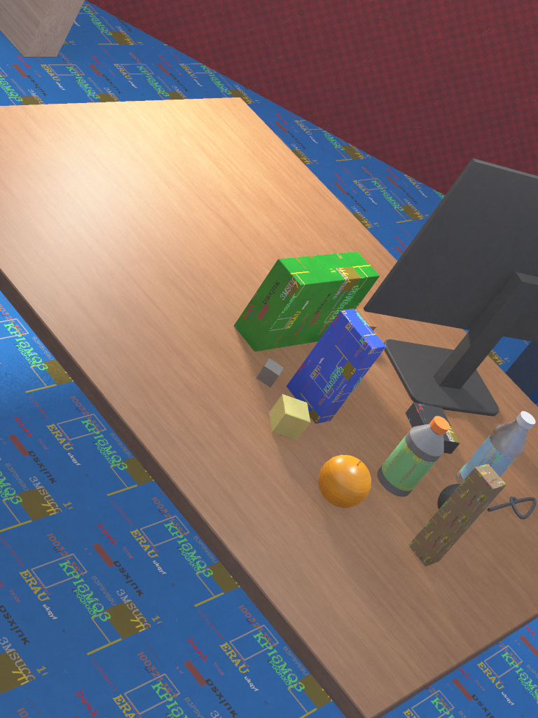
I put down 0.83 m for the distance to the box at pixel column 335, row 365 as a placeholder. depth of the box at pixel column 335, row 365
approximately 2.37 m
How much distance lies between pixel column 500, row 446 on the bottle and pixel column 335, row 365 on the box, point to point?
approximately 0.32 m
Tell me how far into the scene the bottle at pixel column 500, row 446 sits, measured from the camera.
approximately 2.43 m
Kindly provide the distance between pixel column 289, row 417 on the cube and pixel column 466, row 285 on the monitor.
approximately 0.45 m
